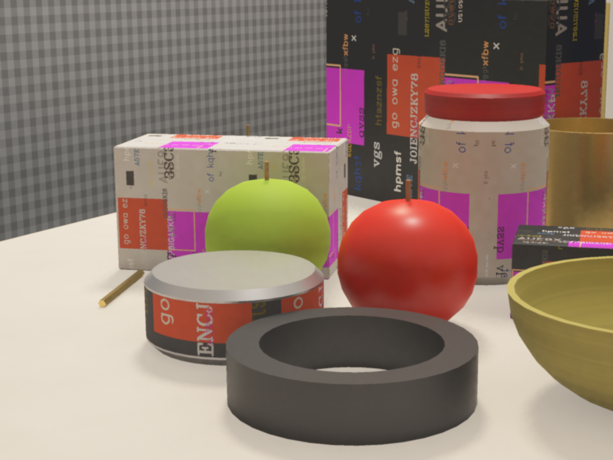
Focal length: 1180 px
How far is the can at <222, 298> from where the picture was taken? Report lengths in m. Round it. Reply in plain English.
The camera is 0.52 m from the can at <222, 298>.
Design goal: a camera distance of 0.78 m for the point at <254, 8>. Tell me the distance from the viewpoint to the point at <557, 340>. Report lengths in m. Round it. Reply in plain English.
The depth is 0.44 m.
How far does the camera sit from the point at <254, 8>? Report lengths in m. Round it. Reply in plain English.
The depth is 1.3 m.
